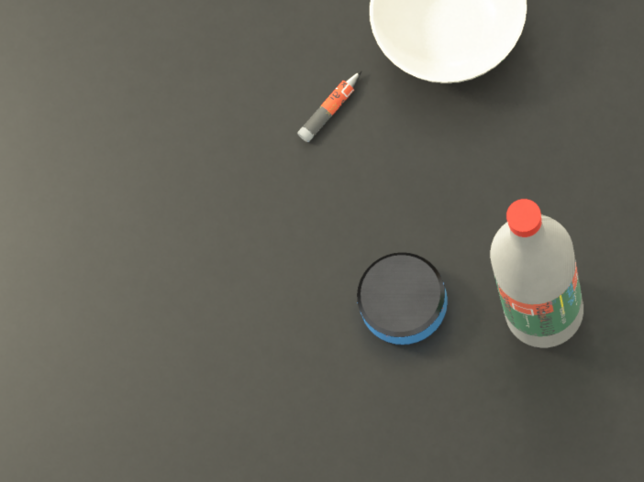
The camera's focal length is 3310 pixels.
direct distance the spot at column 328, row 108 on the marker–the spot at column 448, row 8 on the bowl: 0.16 m
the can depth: 3.18 m
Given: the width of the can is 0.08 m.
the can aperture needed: 0.08 m
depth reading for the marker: 3.14 m
